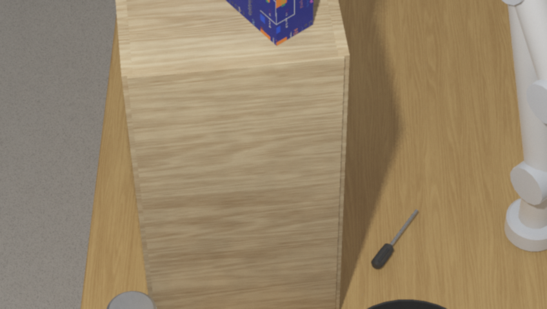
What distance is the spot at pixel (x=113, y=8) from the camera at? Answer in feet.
The depth is 11.3 feet.
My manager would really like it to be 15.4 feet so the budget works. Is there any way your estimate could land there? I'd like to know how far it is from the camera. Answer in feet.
Close to 11.3 feet.
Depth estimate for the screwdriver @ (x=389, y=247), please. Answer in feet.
About 7.3 feet from the camera.
